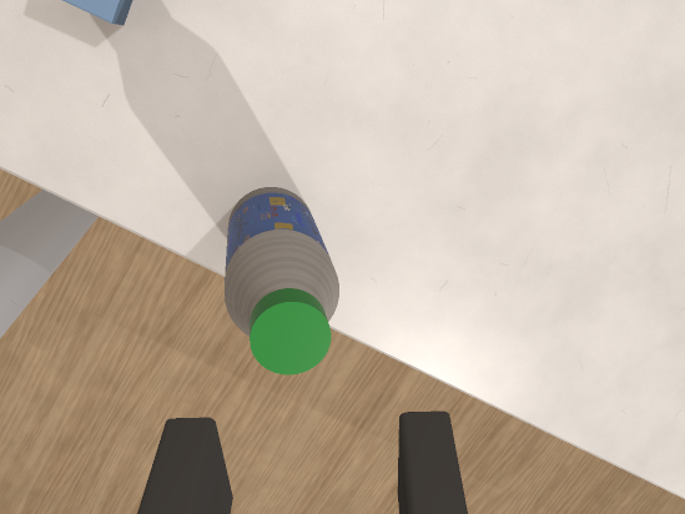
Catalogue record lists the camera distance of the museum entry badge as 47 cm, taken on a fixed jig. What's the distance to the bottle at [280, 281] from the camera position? 23.8 cm
